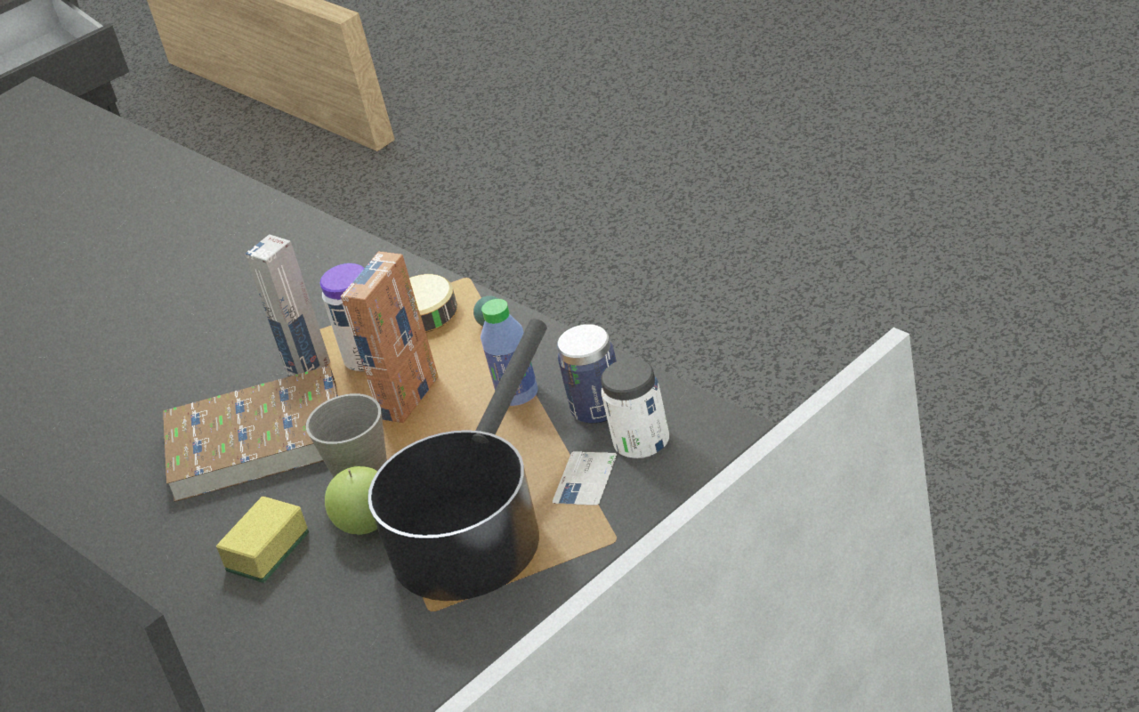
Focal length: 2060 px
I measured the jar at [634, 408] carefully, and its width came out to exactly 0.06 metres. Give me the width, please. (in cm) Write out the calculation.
True span = 6.0 cm, as given
No estimate is needed, so the answer is 6.0 cm.
